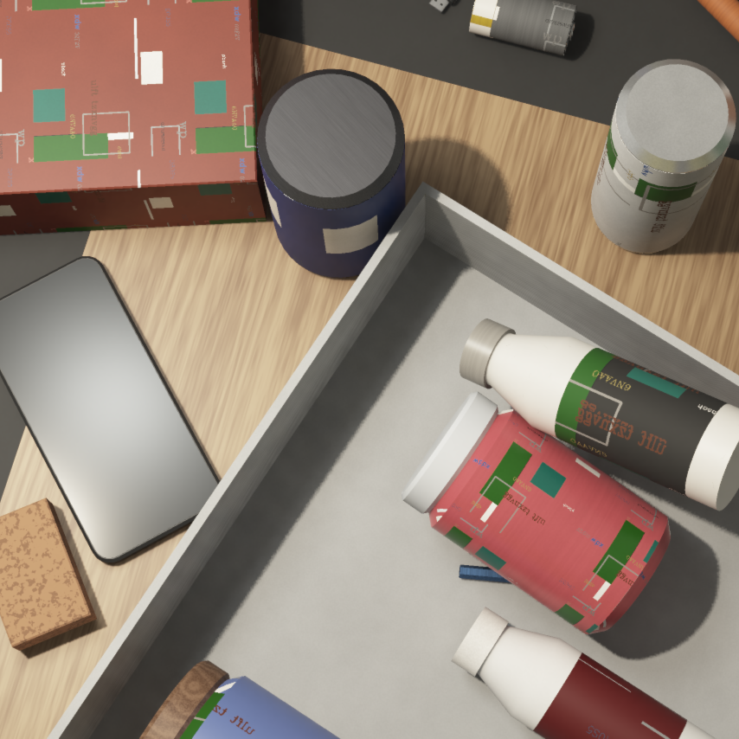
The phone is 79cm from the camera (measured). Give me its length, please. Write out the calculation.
Depth = 79.0 cm, as given
Edges: (29, 283), (166, 536)
Size in pixels = sqrt((166 - 29)**2 + (536 - 283)**2) = 288 px
Focal length ~ 2020 px
Actual size = depth * size in pixels / focal length = 79.0 * 288 / 2020 = 11.3 cm
